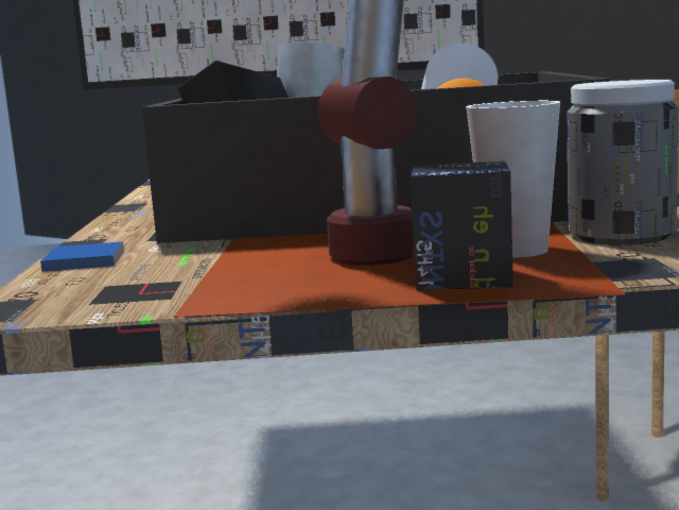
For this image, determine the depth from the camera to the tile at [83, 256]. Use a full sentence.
The camera is separated from the tile at [83, 256] by 73.4 cm.
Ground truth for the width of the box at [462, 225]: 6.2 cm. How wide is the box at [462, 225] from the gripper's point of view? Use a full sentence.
The box at [462, 225] has a width of 6.2 cm.
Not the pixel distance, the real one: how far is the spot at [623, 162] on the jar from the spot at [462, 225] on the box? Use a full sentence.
The distance from the spot at [623, 162] on the jar to the spot at [462, 225] on the box is 16.6 cm.
